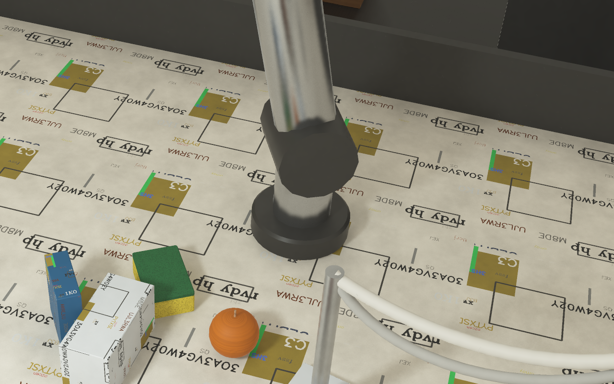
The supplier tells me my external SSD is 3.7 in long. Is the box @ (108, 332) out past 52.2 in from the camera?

No.

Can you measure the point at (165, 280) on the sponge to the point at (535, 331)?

I'd say 18.4 in.

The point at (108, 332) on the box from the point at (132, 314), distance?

About 1.5 in.

